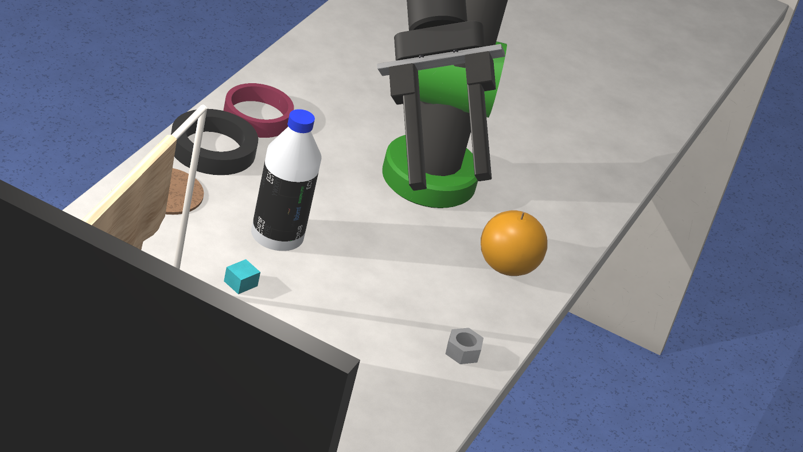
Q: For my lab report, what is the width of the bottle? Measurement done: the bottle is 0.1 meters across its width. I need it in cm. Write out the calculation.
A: Actual span = 10.0 cm (given)
Answer: 10.0 cm
